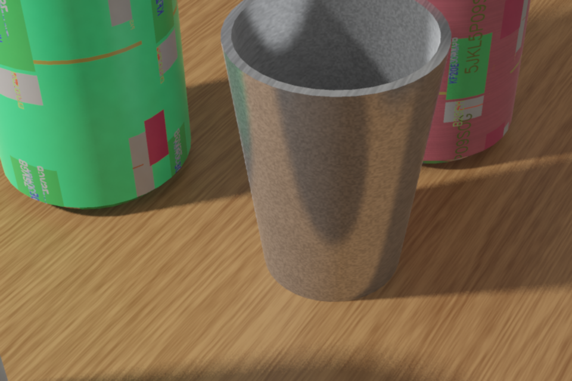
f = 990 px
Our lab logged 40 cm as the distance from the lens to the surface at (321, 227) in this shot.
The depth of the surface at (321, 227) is 40 cm.
